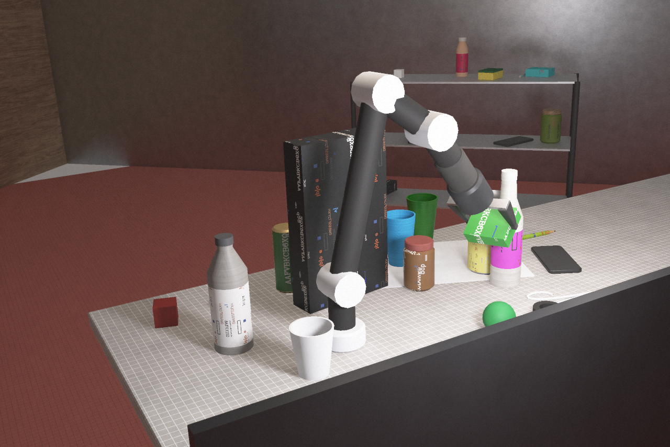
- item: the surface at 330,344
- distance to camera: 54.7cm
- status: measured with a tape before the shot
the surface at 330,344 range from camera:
54.7cm.
